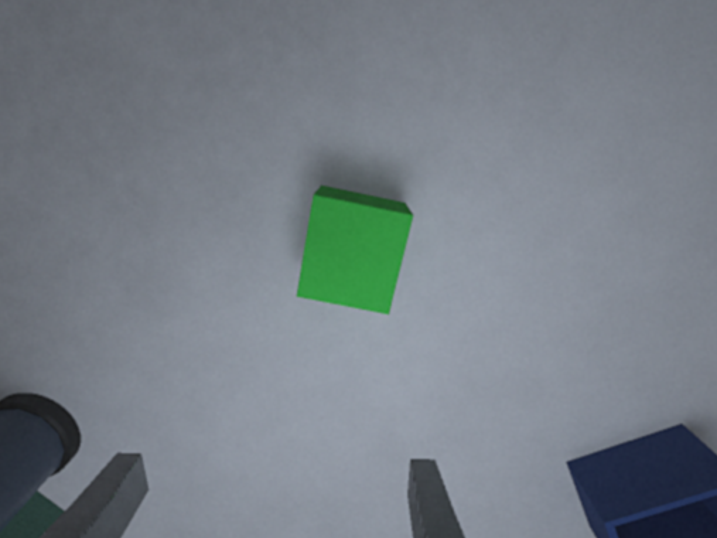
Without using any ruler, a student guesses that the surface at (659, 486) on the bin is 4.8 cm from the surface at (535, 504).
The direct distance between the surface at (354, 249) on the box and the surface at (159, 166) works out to 17.8 cm.
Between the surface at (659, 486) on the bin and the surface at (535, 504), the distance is 12.4 cm.
